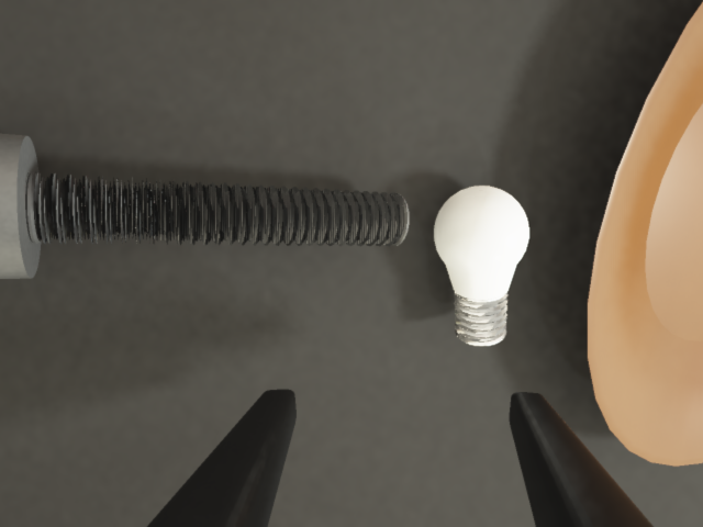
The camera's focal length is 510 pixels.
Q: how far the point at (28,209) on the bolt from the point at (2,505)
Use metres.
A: 0.074
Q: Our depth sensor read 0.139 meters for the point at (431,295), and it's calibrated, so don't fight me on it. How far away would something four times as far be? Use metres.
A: 0.556
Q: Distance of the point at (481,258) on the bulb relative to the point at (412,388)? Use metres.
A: 0.053
